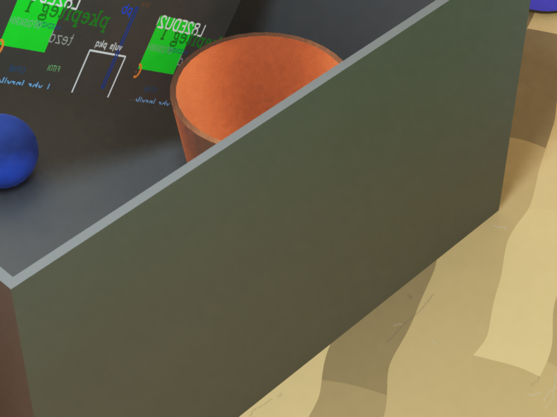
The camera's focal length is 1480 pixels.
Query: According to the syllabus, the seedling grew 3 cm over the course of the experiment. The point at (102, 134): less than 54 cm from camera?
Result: nope
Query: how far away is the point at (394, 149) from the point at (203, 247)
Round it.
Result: roughly 12 cm
